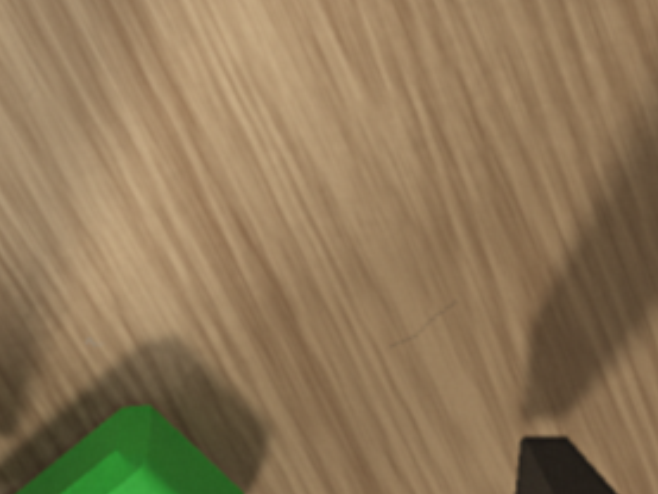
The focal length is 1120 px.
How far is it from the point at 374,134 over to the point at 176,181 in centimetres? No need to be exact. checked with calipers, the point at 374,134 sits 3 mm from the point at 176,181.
Roughly 3 cm. The 3 mm figure must have the wrong number or unit.

